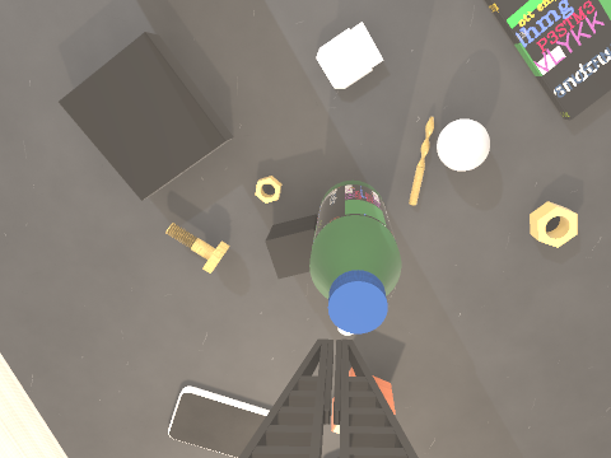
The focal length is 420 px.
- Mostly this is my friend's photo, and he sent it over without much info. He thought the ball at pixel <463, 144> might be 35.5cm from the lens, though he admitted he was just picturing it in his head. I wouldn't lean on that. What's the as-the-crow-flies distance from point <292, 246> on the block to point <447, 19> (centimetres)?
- 20.9cm
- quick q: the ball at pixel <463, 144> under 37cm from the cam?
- Yes
